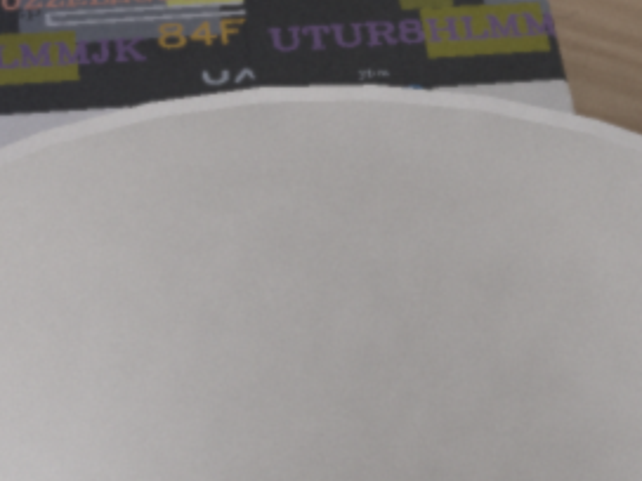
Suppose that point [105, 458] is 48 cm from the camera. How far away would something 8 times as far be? 384 cm
